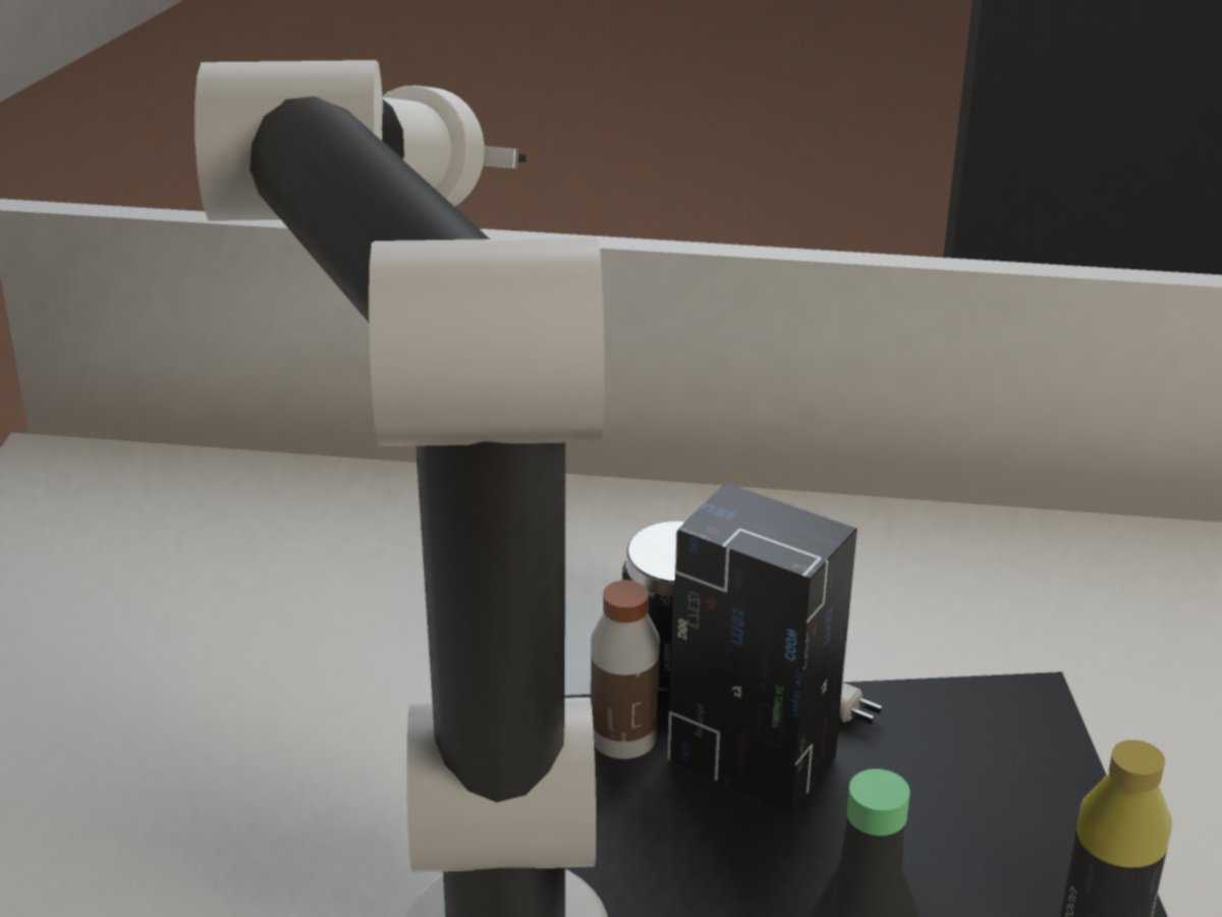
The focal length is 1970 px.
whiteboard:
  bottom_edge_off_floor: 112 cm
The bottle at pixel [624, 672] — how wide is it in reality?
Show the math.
Depth ≈ 131.6 cm
Edges: (591, 668), (658, 668)
Apparent size = 658 − 591 = 67 px
Physical size = depth × apparent size / focal length = 131.6 × 67 / 1970 = 4.5 cm
